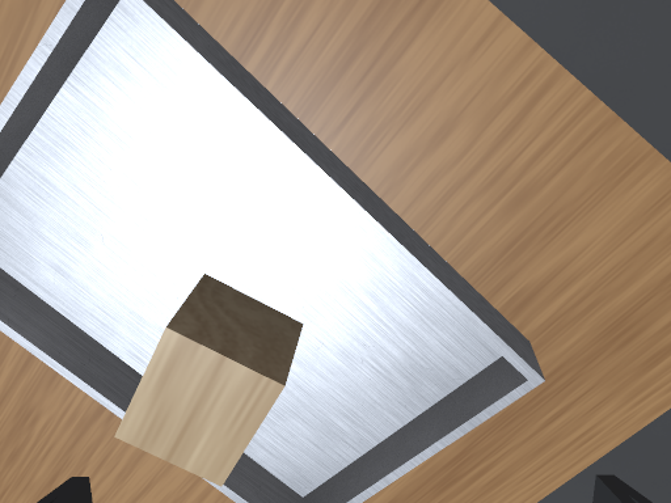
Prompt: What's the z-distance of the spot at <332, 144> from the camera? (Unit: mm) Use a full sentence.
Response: Relative to the camera, the spot at <332, 144> sits at a depth of 165 mm.

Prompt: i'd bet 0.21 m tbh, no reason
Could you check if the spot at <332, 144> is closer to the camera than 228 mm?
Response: yes

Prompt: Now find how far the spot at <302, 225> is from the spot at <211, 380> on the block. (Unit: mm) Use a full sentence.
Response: The segment joining the spot at <211, 380> on the block and the spot at <302, 225> has a length of 55 mm.

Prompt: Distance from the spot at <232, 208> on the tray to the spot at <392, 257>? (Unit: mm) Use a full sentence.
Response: From the spot at <232, 208> on the tray to the spot at <392, 257> it is 54 mm.

